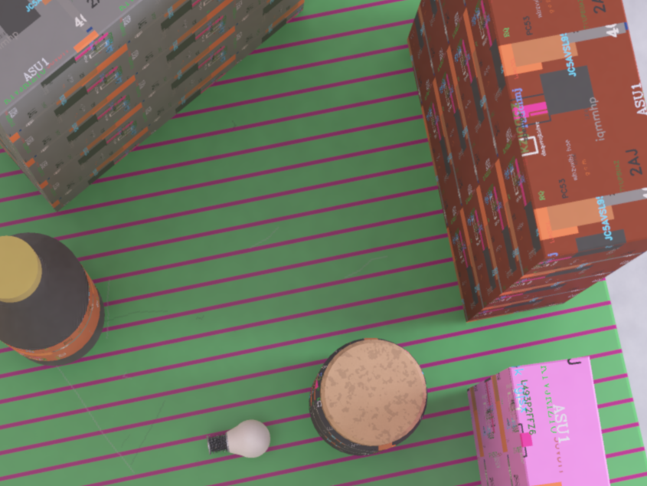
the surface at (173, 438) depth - 111.9 cm.
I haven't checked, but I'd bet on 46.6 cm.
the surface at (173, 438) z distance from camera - 111.9 cm.
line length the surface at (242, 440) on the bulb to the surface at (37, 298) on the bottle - 21 cm.
